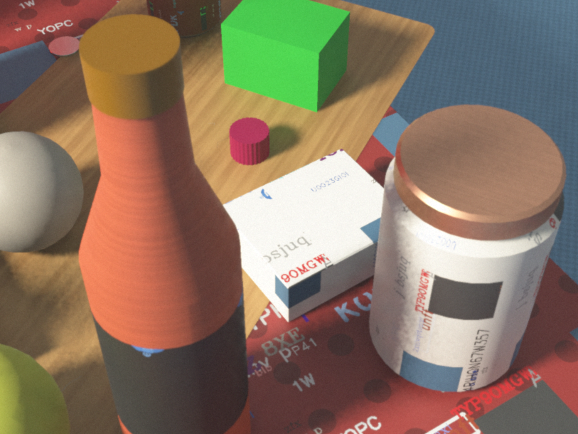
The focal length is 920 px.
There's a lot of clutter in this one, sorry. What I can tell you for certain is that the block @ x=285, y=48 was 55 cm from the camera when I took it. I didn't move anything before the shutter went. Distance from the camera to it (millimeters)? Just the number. 550
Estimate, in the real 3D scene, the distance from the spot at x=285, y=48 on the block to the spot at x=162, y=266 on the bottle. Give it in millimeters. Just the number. 280
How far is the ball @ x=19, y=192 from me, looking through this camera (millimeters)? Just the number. 451
